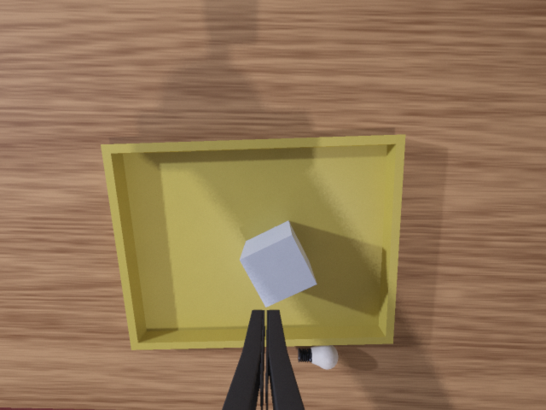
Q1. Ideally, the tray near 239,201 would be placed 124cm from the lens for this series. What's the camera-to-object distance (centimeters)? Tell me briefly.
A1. The distance from the camera to the tray near 239,201 is 25.1cm.

